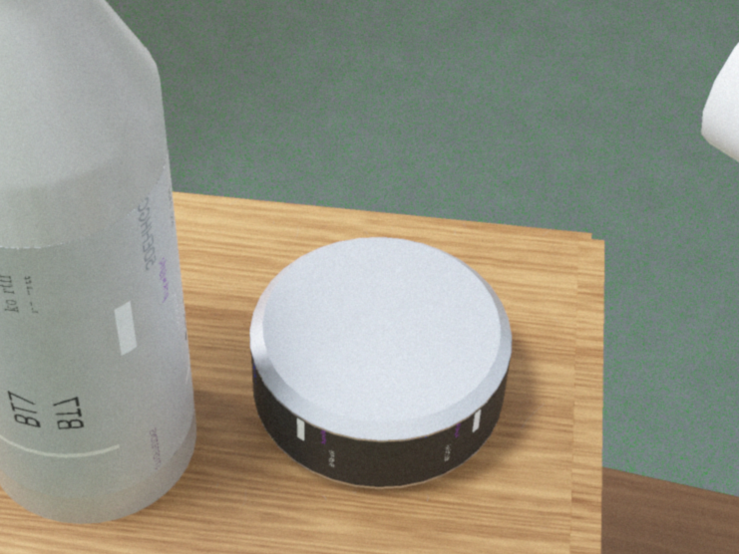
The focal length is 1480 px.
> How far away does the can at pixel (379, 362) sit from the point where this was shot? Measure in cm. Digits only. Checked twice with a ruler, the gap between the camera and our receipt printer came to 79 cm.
46.9
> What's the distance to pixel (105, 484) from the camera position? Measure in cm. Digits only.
45.3
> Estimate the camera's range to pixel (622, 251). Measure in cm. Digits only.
211
